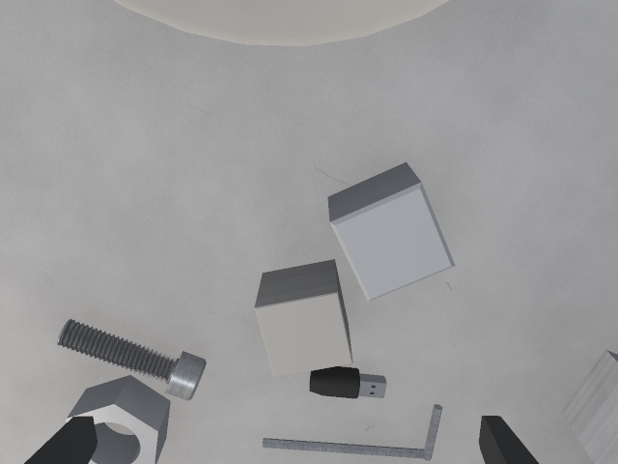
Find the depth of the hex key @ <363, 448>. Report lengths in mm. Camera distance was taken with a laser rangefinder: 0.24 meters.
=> 240
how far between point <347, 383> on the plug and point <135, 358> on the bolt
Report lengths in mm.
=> 88
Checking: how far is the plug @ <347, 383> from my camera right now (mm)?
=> 216
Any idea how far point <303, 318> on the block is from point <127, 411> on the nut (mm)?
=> 89
